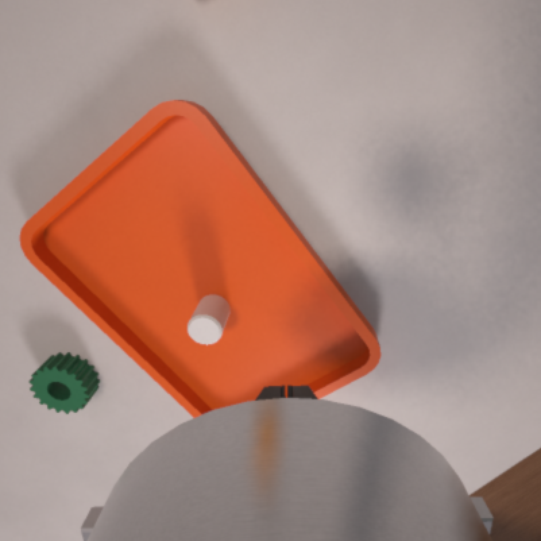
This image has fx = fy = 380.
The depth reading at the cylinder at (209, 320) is 23.1 cm.
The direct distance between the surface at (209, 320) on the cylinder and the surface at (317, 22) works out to 17.3 cm.
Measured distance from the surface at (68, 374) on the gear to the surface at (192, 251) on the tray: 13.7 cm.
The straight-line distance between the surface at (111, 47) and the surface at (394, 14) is 15.4 cm.
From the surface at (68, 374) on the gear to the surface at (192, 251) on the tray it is 13.7 cm.
